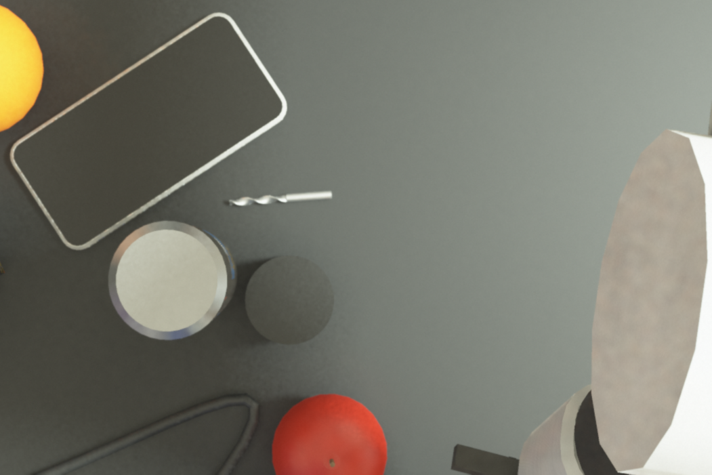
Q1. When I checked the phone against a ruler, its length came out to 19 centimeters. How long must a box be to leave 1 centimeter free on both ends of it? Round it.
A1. 21 centimeters

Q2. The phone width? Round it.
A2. 9 centimeters

